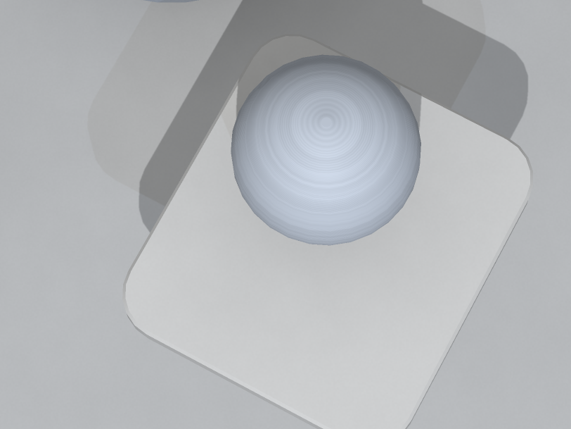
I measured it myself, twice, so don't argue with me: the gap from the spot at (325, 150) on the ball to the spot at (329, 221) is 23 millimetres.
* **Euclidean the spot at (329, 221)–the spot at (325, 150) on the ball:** 23 millimetres
